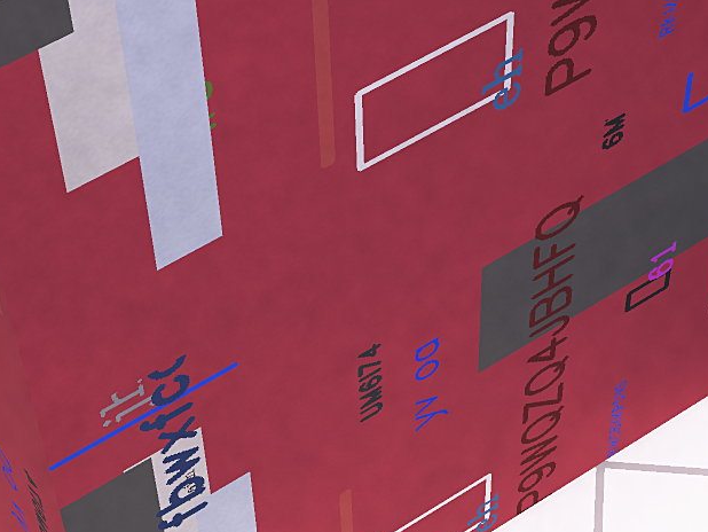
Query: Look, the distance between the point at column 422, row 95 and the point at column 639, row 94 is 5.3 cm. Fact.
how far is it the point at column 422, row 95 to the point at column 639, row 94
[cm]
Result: 5.3 cm
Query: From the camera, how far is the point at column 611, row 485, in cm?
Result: around 44.7 cm
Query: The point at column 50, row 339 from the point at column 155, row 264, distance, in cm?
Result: around 1.8 cm
